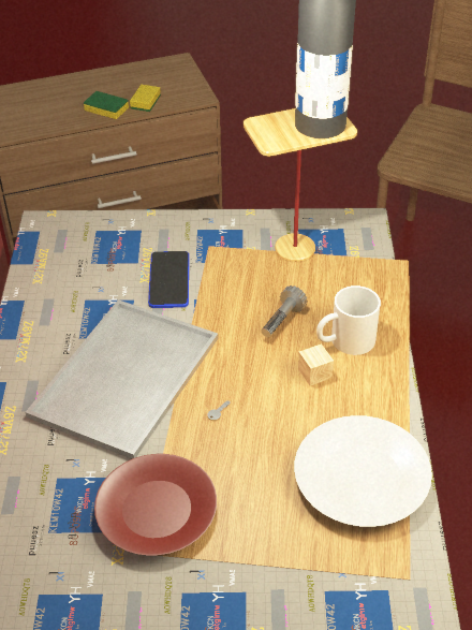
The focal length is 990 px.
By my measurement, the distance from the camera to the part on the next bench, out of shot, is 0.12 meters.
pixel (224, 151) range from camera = 3.75 meters
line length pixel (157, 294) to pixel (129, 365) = 0.17 meters
